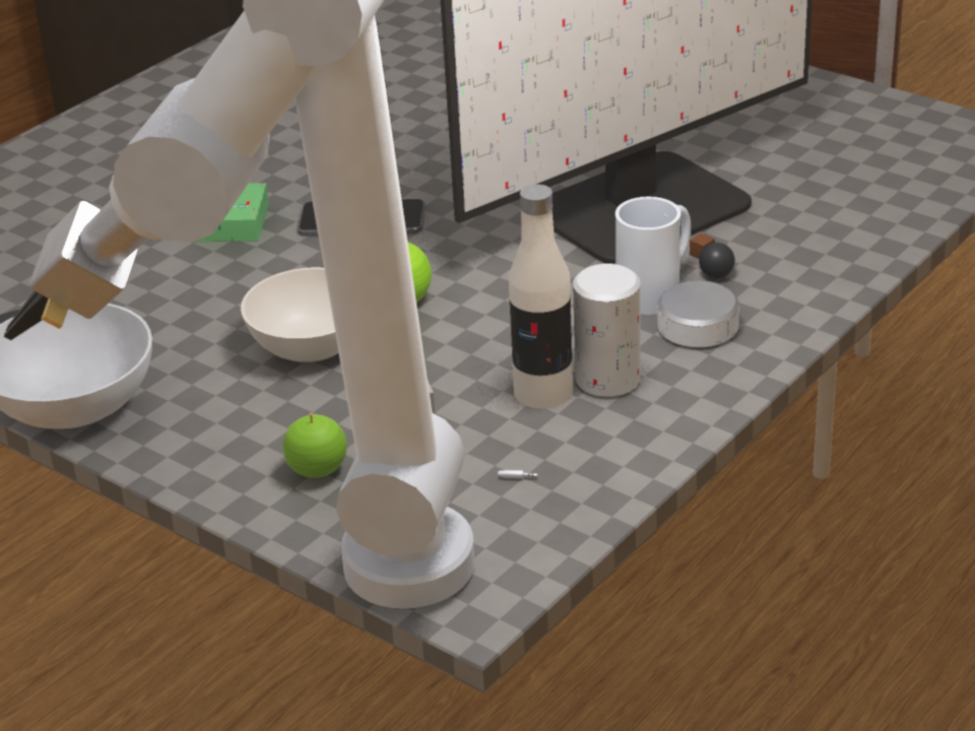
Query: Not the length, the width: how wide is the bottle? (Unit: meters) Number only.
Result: 0.06
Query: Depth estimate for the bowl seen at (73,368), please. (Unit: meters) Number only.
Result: 2.01
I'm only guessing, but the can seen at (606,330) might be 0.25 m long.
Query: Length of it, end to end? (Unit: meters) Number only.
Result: 0.13
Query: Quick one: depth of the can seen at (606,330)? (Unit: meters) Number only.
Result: 1.89
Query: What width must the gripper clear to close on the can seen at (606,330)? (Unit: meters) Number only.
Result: 0.06
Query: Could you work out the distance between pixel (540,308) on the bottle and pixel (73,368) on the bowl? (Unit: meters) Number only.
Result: 0.51
